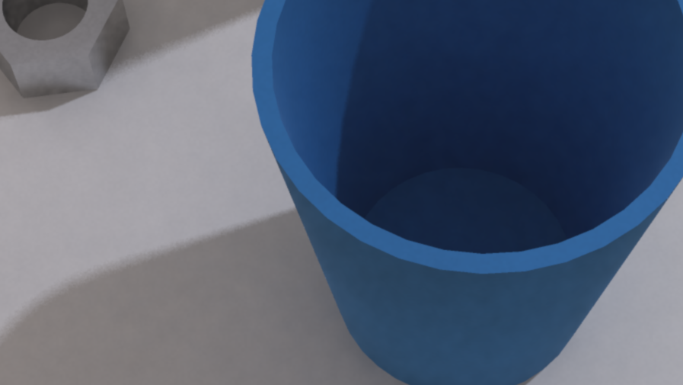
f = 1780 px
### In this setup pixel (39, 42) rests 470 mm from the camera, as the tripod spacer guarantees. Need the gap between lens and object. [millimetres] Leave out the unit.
470

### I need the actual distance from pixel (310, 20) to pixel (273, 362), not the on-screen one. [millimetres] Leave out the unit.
106

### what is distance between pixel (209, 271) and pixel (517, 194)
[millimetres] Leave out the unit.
82

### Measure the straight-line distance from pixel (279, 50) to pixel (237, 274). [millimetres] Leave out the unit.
109

